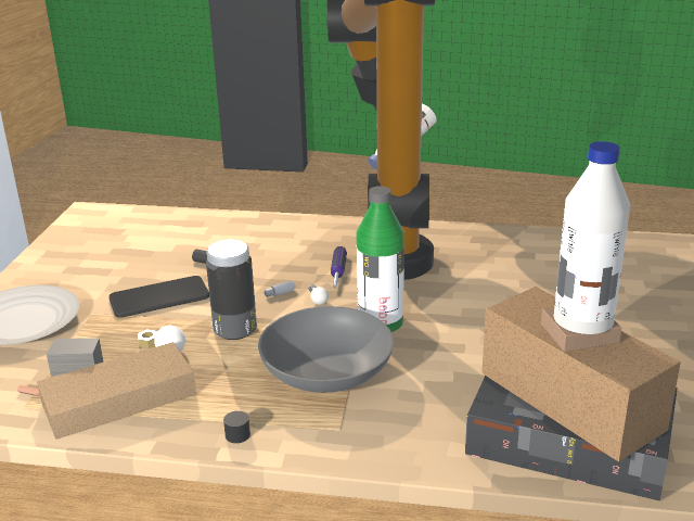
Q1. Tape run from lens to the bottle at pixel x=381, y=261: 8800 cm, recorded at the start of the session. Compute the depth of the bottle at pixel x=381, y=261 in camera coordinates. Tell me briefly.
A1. It looks closer to 123 cm, so I'd double-check that 8800 cm.

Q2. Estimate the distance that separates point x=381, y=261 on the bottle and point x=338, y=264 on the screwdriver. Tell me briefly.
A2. Estimated: 21 cm.

